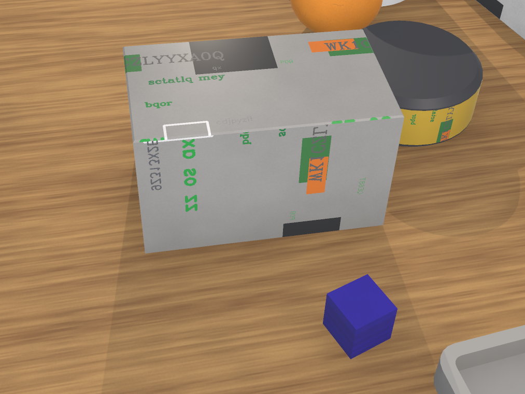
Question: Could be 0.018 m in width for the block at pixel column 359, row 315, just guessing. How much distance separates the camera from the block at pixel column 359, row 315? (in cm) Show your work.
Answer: True size ≈ 3.2 cm
Opposite edges: (329, 331), (389, 299)
Size in the image = √((389 − 329)² + (331 − 299)²) = 68 px
Focal length ≈ 810 px
Distance = focal length × true size ÷ size in the image = 810 × 3.2 ÷ 68 = 38.1 cm
